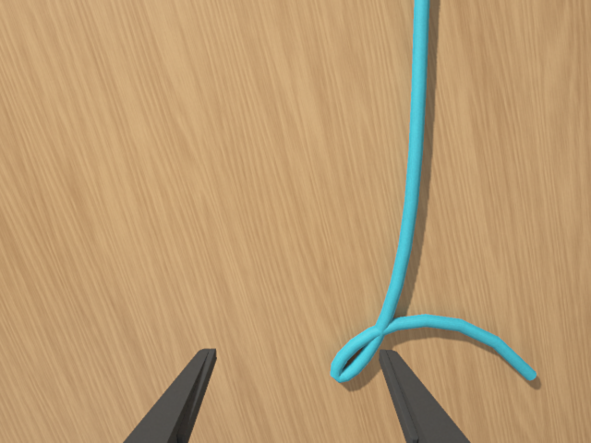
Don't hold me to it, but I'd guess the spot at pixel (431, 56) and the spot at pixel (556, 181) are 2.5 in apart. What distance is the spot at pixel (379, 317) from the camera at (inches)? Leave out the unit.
7.3
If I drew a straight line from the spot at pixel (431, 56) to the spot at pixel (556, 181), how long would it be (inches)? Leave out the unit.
3.4
